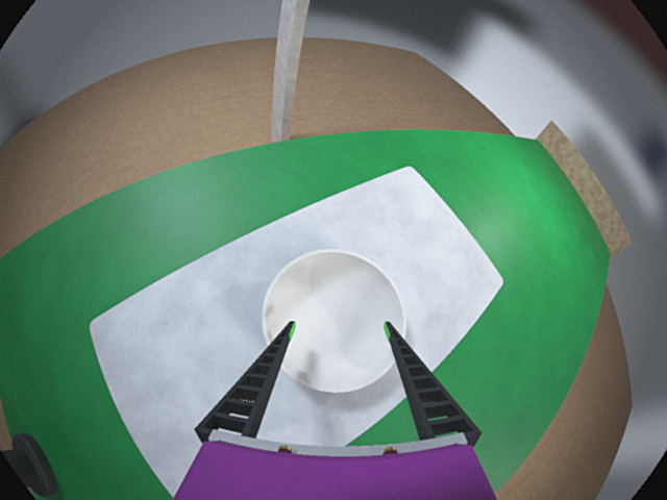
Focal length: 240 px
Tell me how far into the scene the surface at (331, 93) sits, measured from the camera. Approximately 214.4 centimeters
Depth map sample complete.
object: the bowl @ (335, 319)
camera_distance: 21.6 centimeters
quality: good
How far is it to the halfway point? 10.8 centimeters
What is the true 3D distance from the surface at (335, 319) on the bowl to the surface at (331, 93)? Approximately 257 centimeters
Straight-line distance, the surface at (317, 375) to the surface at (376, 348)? Approximately 5.9 centimeters
